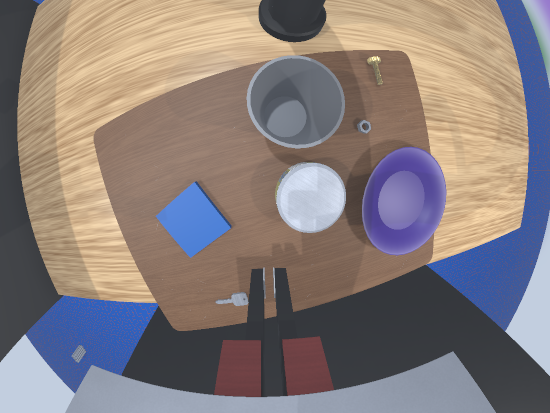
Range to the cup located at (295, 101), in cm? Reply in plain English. In camera coordinates, the cup located at (295, 101) has a depth of 25.1 cm.
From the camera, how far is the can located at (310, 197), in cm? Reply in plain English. Seen from the camera, the can located at (310, 197) lies at a depth of 25 cm.
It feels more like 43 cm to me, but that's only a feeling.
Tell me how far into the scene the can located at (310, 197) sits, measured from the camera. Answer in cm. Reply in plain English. The distance between the lens and the can located at (310, 197) is 25 cm.
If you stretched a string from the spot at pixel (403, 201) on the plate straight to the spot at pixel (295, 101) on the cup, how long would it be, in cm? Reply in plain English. The straight-line distance between the spot at pixel (403, 201) on the plate and the spot at pixel (295, 101) on the cup is 21.3 cm.
